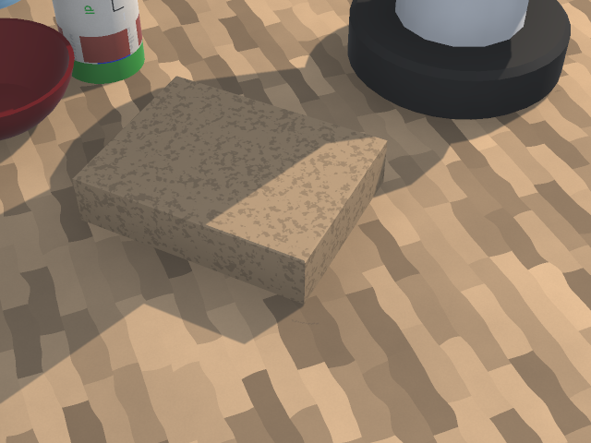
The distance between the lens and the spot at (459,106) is 53.9 cm.
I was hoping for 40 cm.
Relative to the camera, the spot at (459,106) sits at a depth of 53.9 cm.
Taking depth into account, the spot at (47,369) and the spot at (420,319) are 17.5 cm apart.
